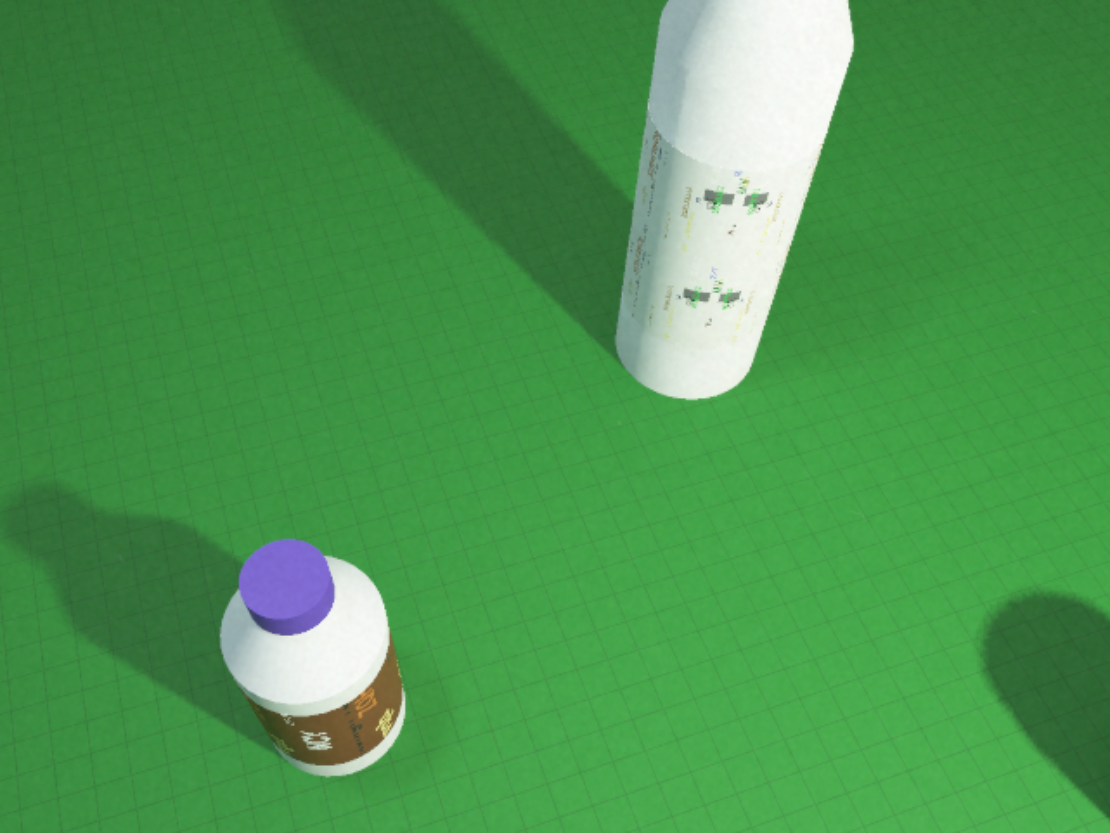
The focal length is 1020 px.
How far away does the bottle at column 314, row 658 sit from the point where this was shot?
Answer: 35.1 cm.
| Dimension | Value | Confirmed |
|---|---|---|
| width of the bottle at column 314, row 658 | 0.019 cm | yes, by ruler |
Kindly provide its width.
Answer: That 0.019 cm doesn't fit this picture. I'd estimate 5.6 cm.
